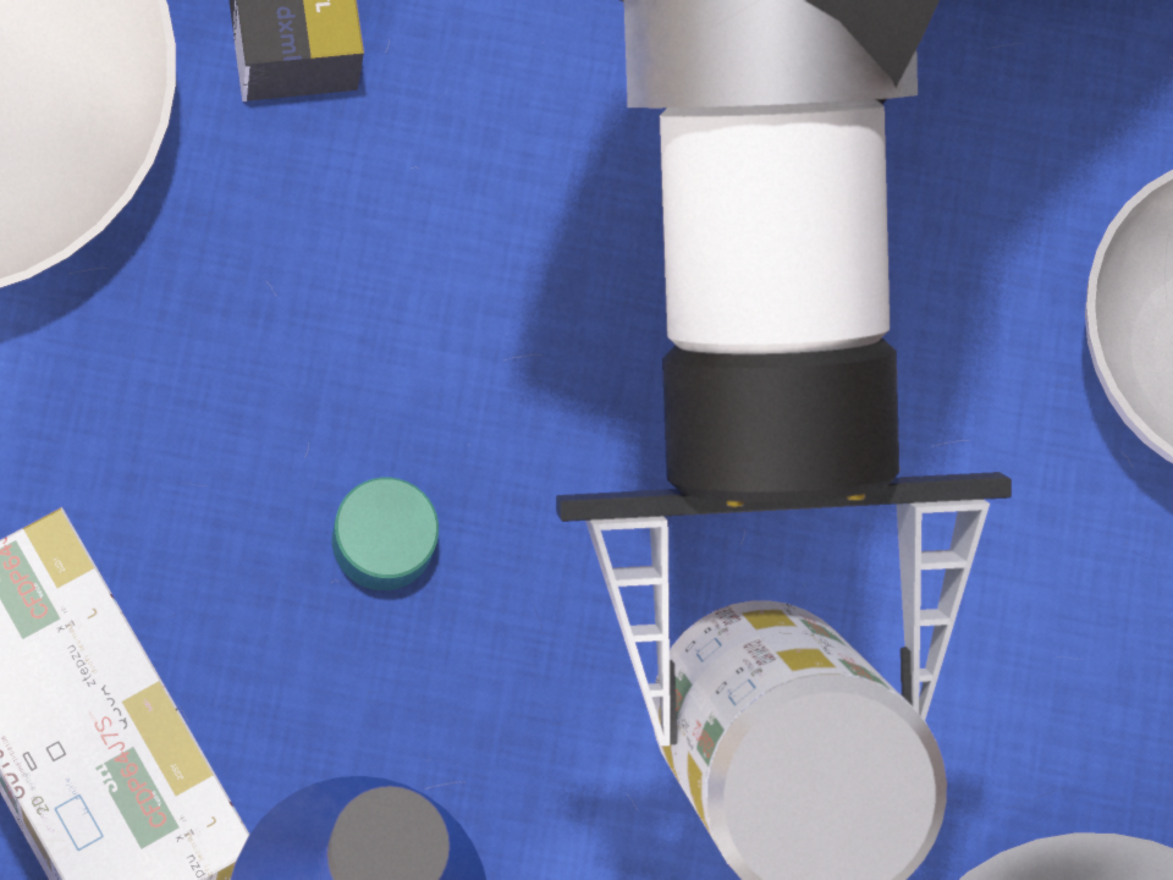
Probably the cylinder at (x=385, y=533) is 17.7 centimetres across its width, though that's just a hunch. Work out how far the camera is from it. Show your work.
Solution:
Physical size ≈ 3.7 cm
Opposite edges: (332, 534), (438, 534)
Apparent size = 438 - 332 = 106 px
Focal length ≈ 3190 px
Depth = focal length * physical size / apparent size = 3190 * 3.7 / 106 = 111.3 cm
